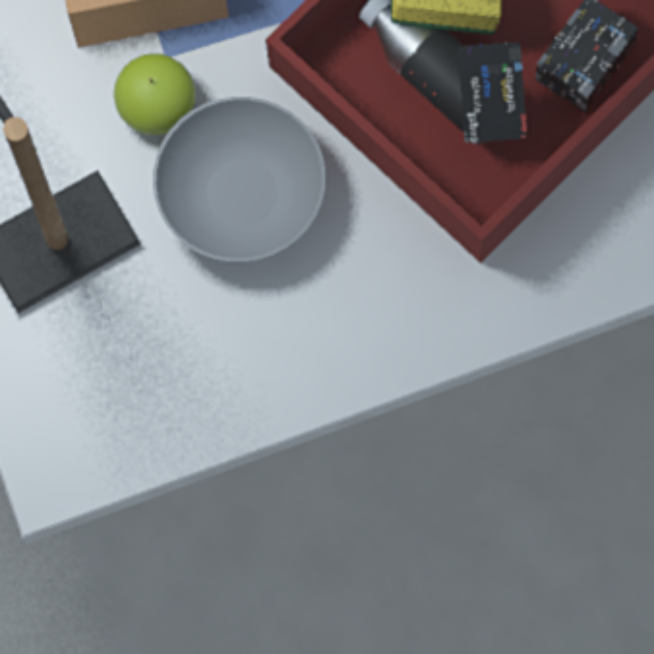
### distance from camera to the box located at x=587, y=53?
294cm

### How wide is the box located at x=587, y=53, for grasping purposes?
6cm

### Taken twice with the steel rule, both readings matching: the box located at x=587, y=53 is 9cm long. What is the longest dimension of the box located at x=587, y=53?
9cm

